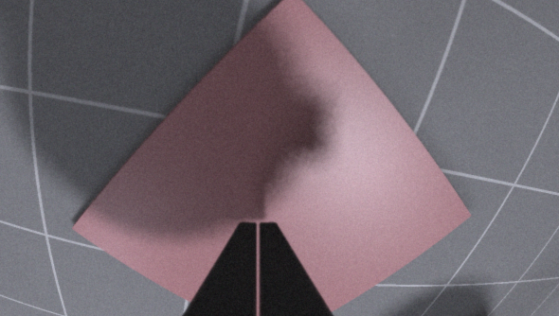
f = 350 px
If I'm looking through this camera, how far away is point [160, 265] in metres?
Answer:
Point [160, 265] is at a depth of 0.121 m.
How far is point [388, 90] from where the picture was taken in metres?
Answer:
The distance from the camera to point [388, 90] is 0.098 m.
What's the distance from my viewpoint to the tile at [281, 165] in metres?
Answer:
The camera sees the tile at [281, 165] at a depth of 0.103 m.
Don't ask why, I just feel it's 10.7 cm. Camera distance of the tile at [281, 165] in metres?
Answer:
The camera is separated from the tile at [281, 165] by 0.103 m.
